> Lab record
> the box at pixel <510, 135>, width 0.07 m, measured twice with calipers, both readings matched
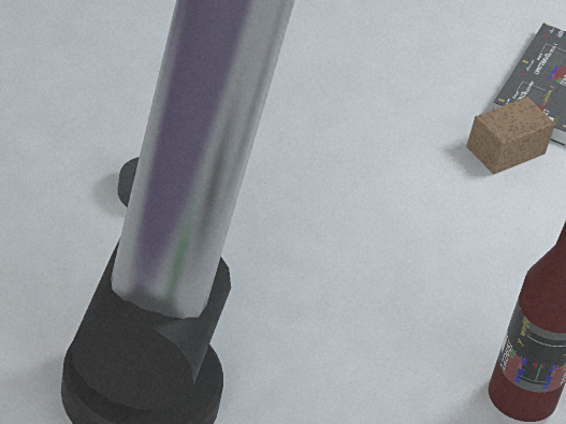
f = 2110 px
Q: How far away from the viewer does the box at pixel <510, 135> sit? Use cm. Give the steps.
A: Physical size ~ 7.0 cm (as stated)
Edge pixels: (499, 107), (521, 162)
Size in pixels = sqrt((521 - 499)**2 + (162 - 107)**2) = 59 px
Depth = focal length * physical size / size in pixels = 2110 * 7.0 / 59 = 250.3 cm
